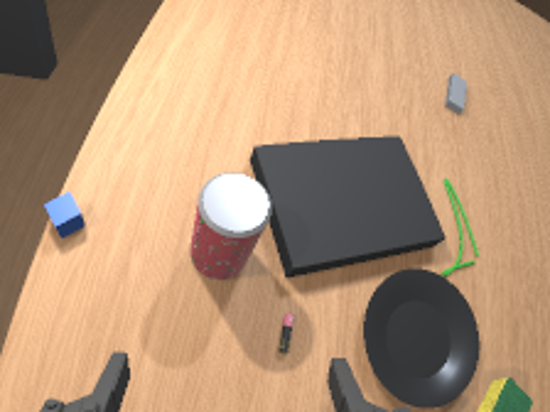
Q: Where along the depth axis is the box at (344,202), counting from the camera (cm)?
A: 50.9 cm.
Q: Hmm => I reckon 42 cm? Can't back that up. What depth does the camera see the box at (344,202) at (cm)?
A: 50.9 cm.
